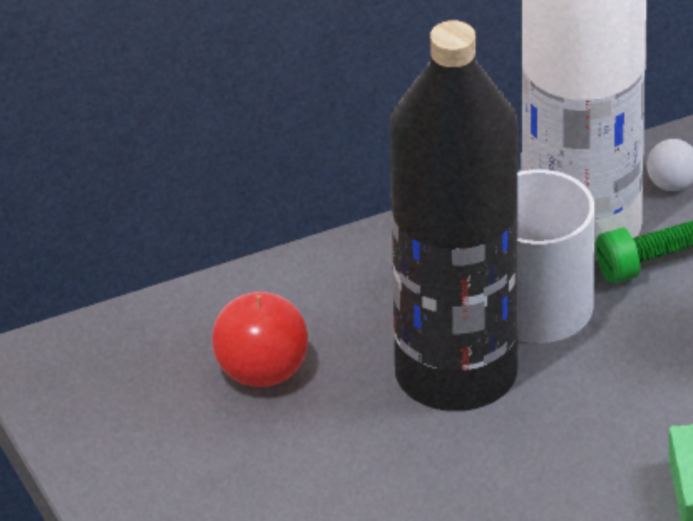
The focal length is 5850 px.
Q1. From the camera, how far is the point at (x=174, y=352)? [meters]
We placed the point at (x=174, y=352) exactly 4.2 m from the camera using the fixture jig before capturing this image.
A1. 4.2

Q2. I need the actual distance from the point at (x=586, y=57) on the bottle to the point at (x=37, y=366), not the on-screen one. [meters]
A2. 0.45

